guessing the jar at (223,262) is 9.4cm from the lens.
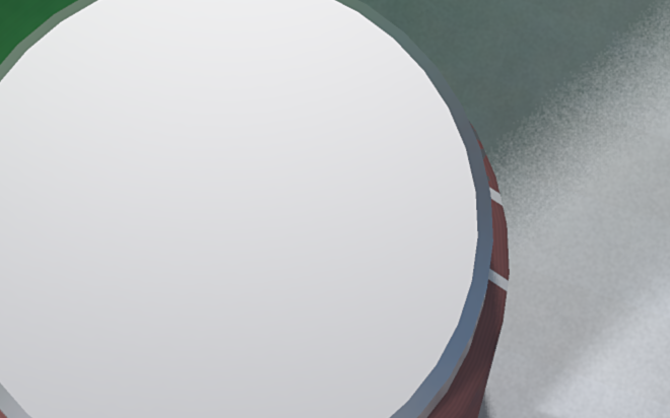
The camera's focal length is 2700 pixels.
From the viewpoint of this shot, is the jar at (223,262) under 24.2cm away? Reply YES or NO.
NO

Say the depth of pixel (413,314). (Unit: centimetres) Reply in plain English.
The z-distance from the camera to pixel (413,314) is 32.8cm.

